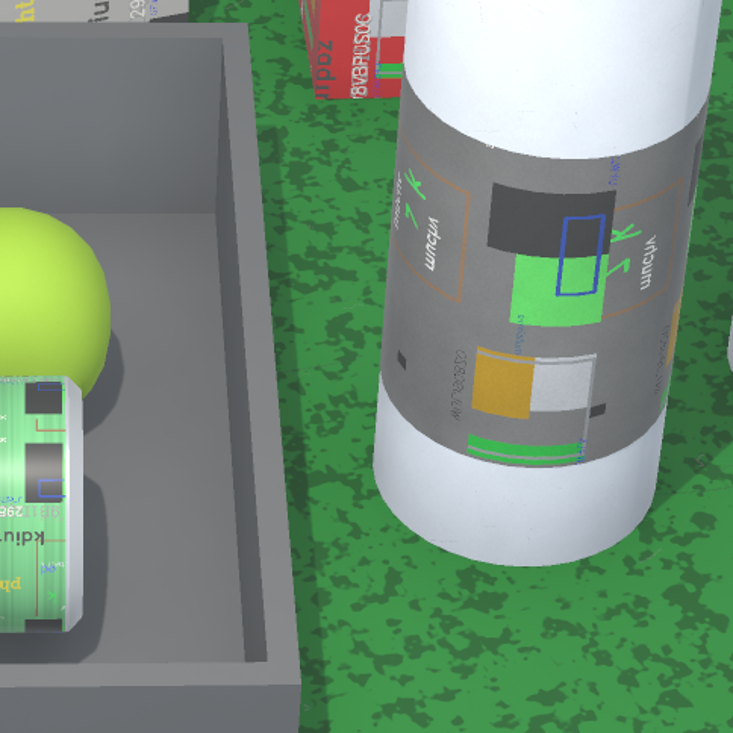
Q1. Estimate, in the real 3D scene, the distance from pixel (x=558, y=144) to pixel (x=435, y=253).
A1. About 2.4 in.

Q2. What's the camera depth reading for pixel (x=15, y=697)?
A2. About 41.1 in.

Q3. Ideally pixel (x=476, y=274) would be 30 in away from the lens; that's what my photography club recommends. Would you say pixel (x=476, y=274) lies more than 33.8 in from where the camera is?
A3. Yes.

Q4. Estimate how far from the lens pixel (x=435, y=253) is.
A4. About 44.8 in.

